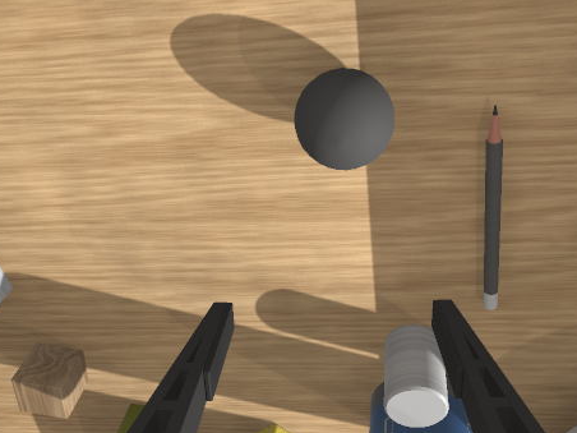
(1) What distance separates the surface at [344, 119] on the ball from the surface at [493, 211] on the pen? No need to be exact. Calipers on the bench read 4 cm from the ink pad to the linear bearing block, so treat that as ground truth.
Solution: 10 cm or so.
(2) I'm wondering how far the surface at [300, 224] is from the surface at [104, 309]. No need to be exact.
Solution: About 15 cm apart.
